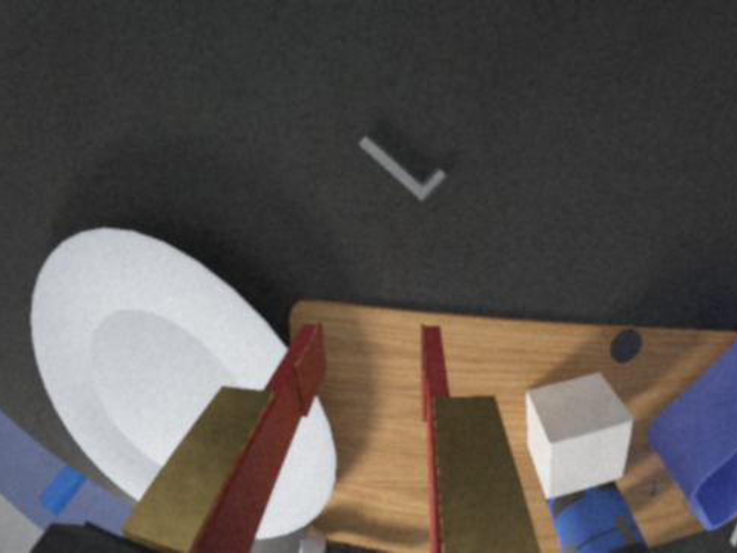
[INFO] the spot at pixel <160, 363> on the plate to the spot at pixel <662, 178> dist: 314 millimeters
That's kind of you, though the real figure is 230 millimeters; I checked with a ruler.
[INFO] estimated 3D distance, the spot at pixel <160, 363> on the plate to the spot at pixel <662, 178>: 230 millimeters
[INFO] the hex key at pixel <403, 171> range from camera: 120 millimeters
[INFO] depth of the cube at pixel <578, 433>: 109 millimeters
